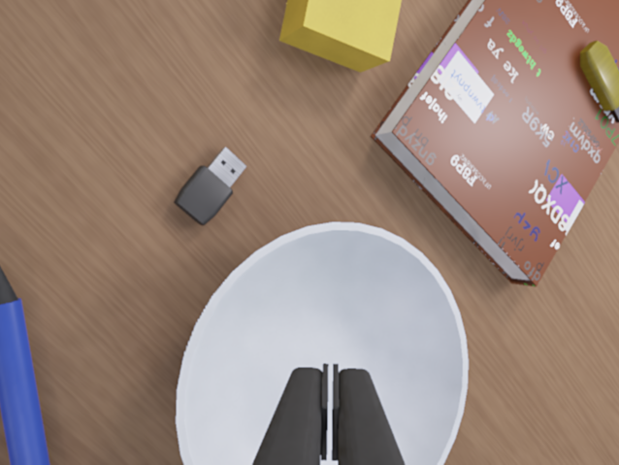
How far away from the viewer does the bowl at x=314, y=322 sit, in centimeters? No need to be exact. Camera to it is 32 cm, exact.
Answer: 32 cm, as you mentioned.
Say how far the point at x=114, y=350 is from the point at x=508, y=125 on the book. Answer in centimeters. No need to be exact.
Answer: 25 cm
